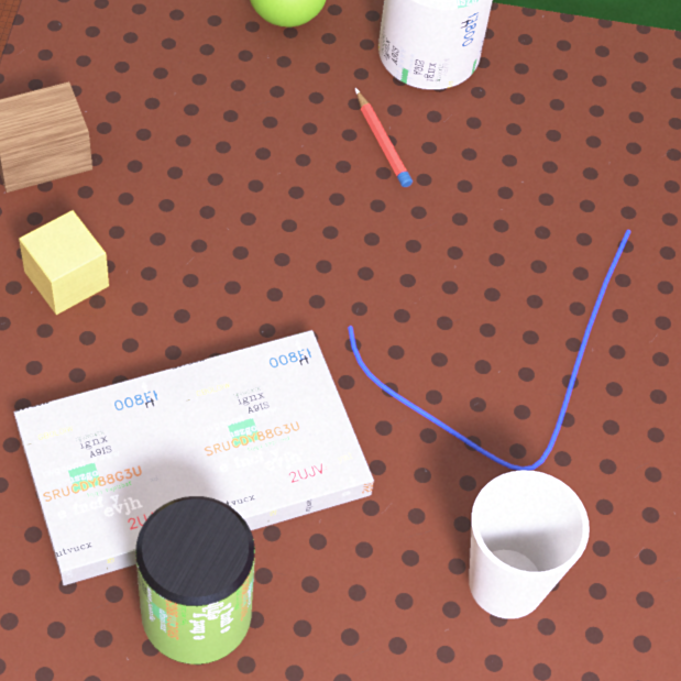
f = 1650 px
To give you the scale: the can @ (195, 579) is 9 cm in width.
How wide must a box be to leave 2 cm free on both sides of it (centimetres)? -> 13 cm
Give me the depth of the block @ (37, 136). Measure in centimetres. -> 161.7 cm
